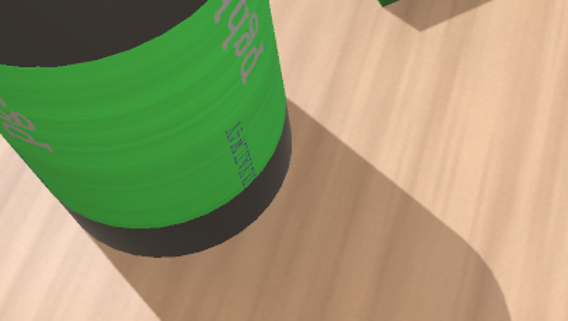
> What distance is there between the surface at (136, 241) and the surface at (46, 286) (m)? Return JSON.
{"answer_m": 0.02}
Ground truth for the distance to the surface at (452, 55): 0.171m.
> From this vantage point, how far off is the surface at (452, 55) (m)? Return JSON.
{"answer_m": 0.171}
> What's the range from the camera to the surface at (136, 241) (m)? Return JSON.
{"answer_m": 0.149}
